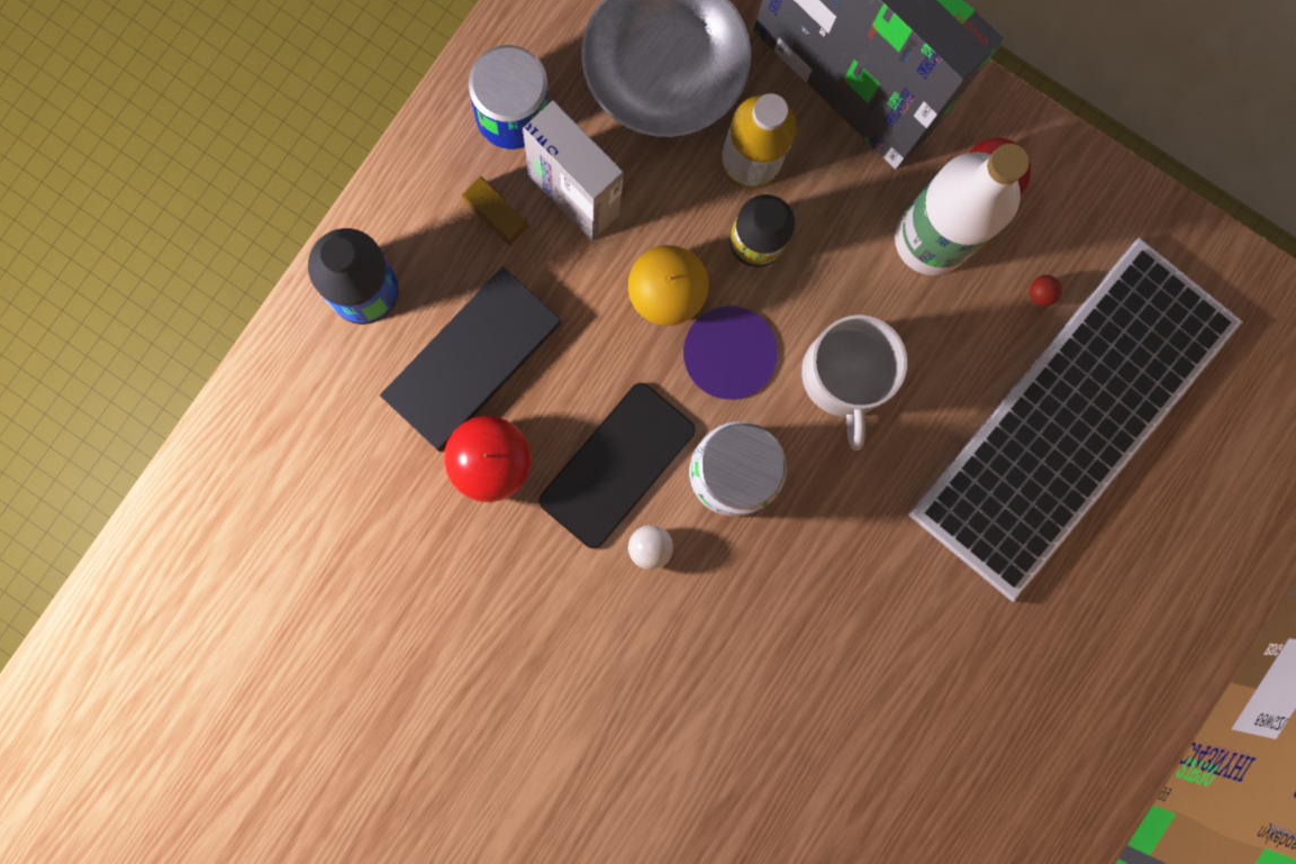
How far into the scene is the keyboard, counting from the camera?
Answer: About 164 cm.
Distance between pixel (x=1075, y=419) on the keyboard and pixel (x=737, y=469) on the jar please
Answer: Somewhere around 35 cm.
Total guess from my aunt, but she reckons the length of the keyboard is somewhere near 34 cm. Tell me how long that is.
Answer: 36 cm or so.
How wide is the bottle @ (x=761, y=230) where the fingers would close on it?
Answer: My estimate is 5 cm.
